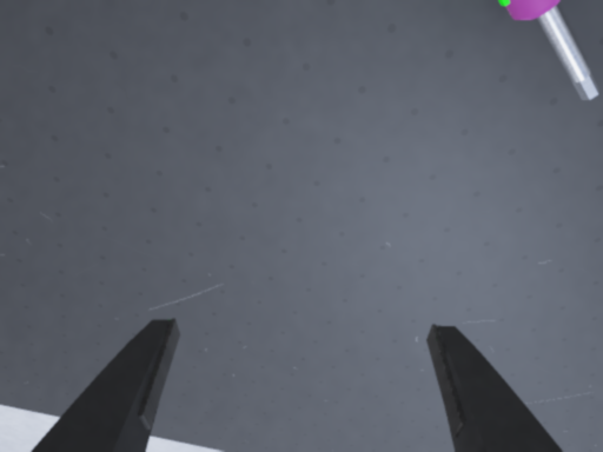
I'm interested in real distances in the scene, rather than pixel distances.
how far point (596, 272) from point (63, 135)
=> Roughly 297 mm
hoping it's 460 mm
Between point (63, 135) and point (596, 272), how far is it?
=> Roughly 297 mm
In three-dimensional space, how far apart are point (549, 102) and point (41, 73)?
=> Roughly 218 mm
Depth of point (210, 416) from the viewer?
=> Roughly 366 mm
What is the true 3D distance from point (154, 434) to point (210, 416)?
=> Roughly 86 mm
